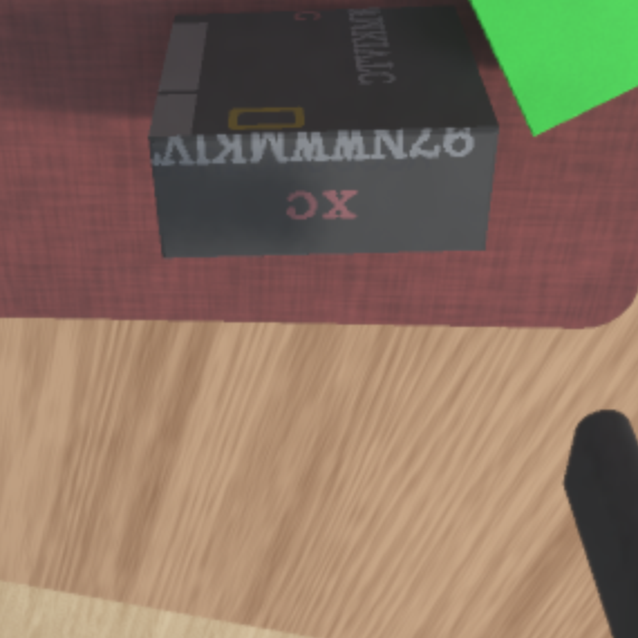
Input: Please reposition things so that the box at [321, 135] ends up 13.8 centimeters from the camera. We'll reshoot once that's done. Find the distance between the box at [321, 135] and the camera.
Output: 18.6 centimeters
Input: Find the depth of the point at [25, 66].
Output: 24.1 centimeters
